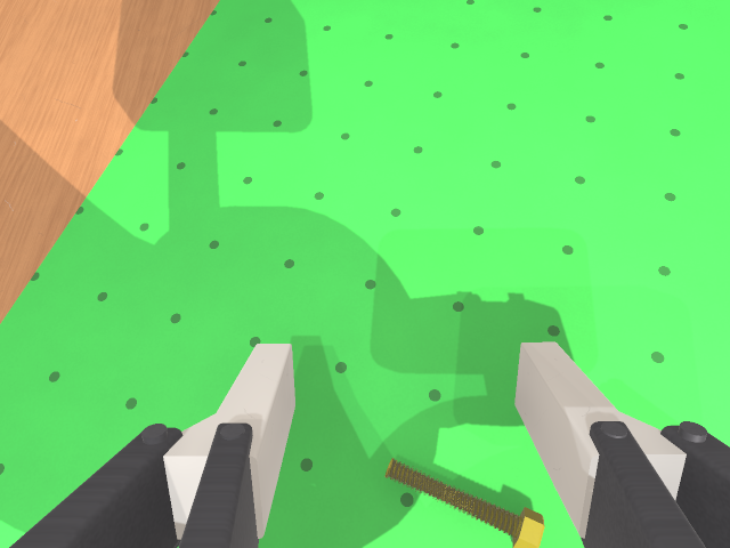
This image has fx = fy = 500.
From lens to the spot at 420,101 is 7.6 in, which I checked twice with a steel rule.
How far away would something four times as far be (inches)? 30.4 in
